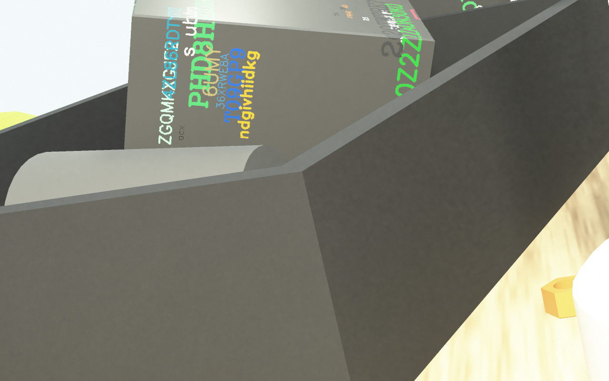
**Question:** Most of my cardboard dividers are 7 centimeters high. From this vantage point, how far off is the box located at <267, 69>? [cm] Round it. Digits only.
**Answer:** 53

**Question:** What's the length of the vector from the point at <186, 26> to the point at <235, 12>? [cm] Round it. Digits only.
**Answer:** 3

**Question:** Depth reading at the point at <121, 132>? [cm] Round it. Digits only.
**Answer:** 71

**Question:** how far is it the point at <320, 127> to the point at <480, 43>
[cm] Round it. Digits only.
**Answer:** 18

